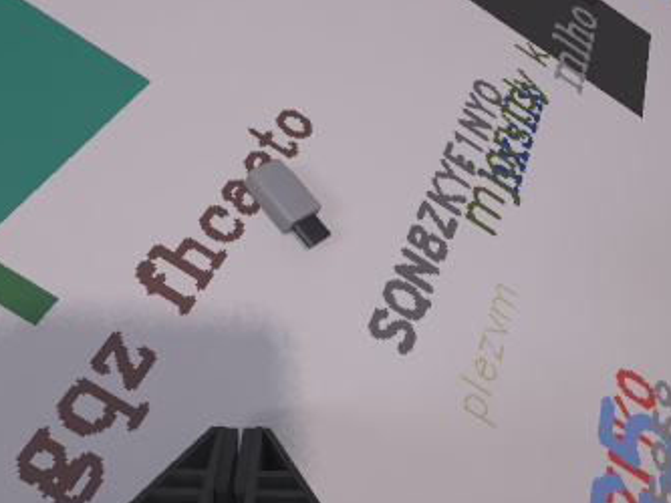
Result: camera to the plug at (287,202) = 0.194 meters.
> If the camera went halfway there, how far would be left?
That comes to 0.097 meters.
